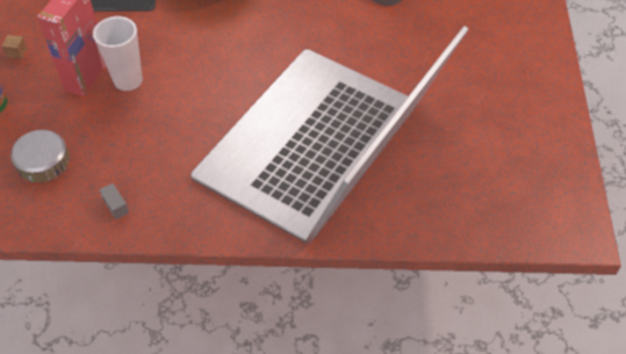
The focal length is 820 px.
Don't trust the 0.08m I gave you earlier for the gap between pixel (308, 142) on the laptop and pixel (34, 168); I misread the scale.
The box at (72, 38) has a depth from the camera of 1.33m.
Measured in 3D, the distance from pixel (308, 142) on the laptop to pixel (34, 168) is 0.43m.
